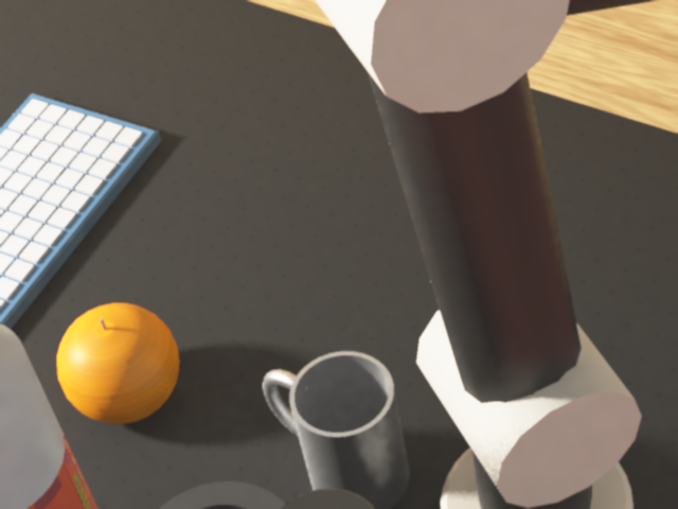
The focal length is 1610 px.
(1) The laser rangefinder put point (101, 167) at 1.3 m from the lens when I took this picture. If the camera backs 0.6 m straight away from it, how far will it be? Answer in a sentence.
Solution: That comes to 1.9 m.
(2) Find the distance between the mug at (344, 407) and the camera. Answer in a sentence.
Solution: The depth at the mug at (344, 407) is 1.082 m.
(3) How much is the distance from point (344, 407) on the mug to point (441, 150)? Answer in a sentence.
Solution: Going straight from point (344, 407) on the mug to point (441, 150) covers 0.39 m.
